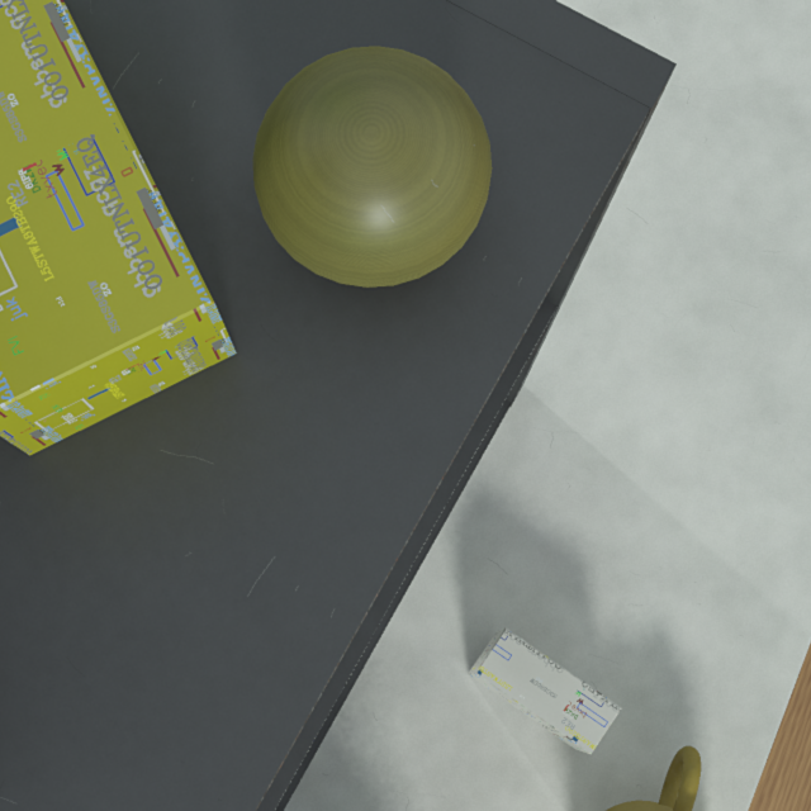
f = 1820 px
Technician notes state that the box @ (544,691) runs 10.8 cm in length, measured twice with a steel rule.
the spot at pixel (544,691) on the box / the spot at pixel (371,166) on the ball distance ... 79.3 cm
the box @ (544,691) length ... 10.8 cm
